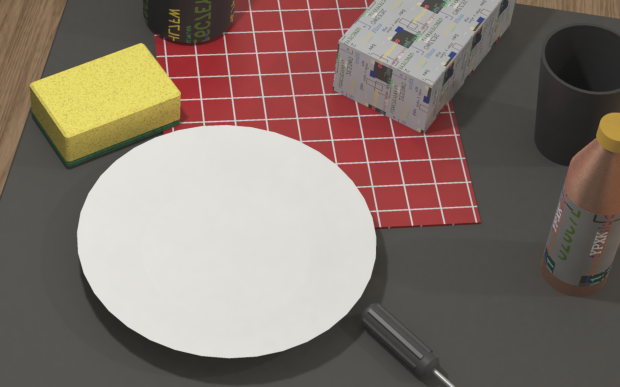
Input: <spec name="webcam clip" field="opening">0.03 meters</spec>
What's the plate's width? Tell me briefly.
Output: Edge to edge, the plate spans 0.24 meters.
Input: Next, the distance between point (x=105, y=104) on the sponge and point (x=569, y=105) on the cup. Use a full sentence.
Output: The segment joining point (x=105, y=104) on the sponge and point (x=569, y=105) on the cup has a length of 0.4 meters.
